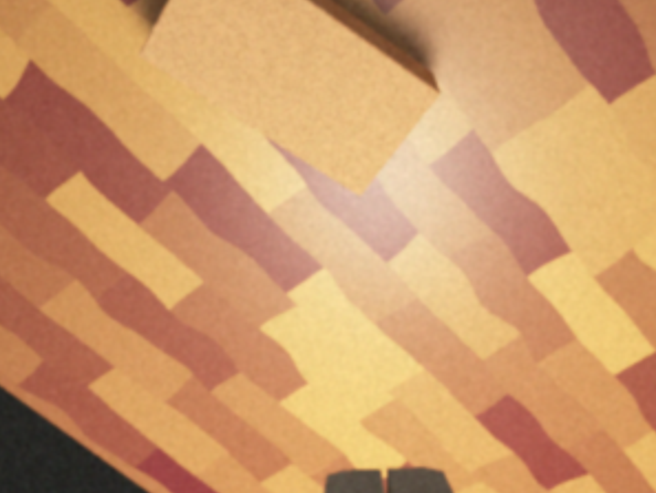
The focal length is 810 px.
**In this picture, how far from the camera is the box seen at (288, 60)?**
37 cm from the camera.

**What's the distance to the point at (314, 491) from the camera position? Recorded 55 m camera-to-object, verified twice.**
That 55 m doesn't fit this picture. I'd estimate 55 cm.

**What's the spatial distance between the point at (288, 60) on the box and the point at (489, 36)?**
10 cm

